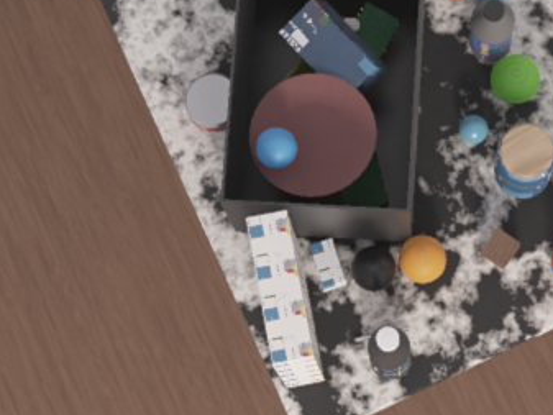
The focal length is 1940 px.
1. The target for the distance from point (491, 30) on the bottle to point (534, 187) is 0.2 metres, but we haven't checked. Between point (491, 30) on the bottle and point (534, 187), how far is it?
I'd say 0.24 metres.
